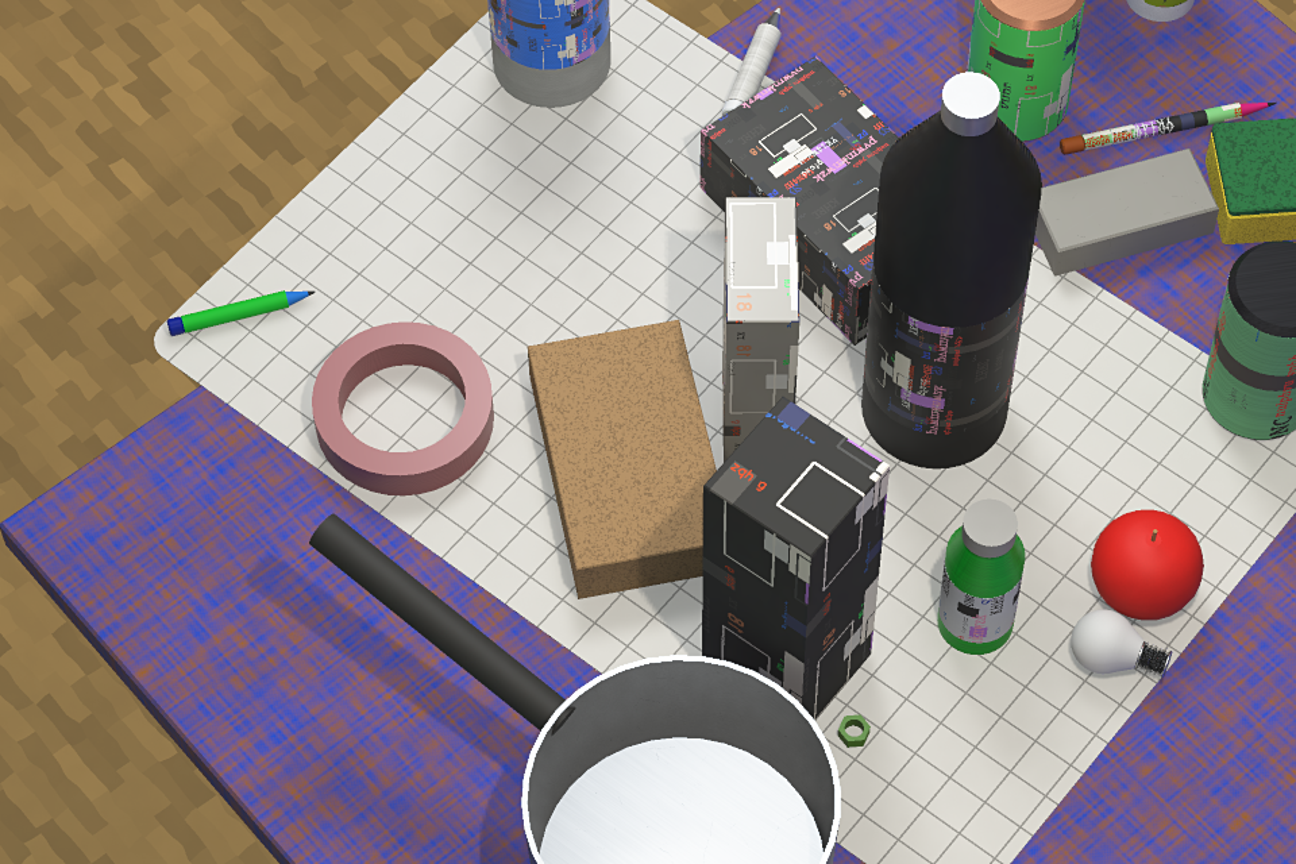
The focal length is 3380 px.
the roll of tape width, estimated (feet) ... 0.3
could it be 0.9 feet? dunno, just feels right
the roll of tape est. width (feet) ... 0.3
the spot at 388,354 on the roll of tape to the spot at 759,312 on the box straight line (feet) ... 0.9
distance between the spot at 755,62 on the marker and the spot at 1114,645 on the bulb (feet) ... 1.5
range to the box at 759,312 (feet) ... 6.1
